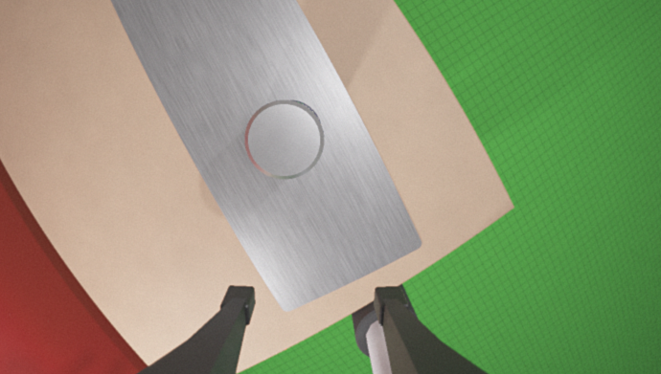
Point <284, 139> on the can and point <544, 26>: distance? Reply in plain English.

I'd say 1248 mm.

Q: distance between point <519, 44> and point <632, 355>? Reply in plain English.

~1643 mm

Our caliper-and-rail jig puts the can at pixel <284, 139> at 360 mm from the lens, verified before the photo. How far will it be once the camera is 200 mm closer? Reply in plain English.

That comes to 160 mm.

